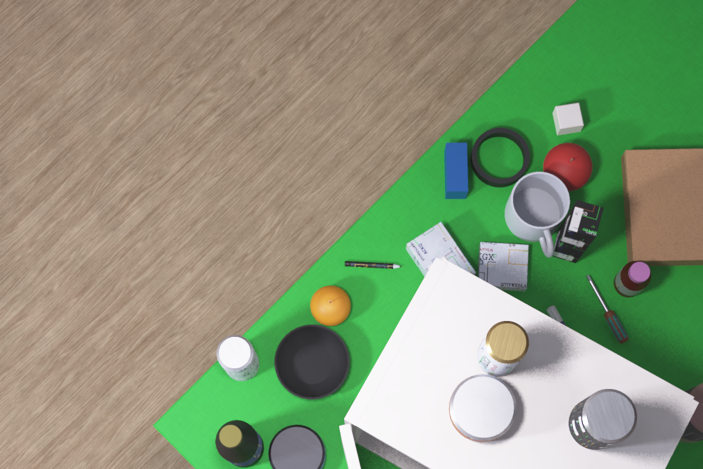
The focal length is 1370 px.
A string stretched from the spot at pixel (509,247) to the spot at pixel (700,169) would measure 0.32 m.
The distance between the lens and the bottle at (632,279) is 2.04 m.
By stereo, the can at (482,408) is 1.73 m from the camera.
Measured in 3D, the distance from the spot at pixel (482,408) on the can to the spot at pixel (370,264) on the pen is 0.45 m.
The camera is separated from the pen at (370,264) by 2.12 m.
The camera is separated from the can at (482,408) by 1.73 m.
